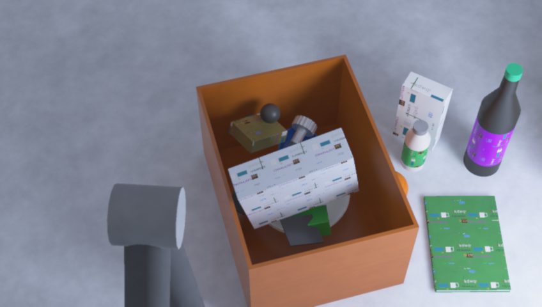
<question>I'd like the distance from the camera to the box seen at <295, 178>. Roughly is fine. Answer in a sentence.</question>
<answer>The distance between the lens and the box seen at <295, 178> is 1.5 m.</answer>
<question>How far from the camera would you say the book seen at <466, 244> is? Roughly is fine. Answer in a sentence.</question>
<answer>The range from the camera to the book seen at <466, 244> is 1.7 m.</answer>
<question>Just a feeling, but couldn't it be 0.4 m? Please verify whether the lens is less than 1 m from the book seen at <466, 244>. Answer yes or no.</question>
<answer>No</answer>
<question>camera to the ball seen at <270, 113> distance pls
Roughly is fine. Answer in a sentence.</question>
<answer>Measured from the camera, the ball seen at <270, 113> is 1.7 m away.</answer>
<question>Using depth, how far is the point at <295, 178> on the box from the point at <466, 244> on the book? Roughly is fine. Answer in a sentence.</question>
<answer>The vector from the point at <295, 178> on the box to the point at <466, 244> on the book has a length of 0.4 m.</answer>
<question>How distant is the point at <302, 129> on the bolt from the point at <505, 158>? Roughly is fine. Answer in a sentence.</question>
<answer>The direct distance between the point at <302, 129> on the bolt and the point at <505, 158> works out to 0.4 m.</answer>
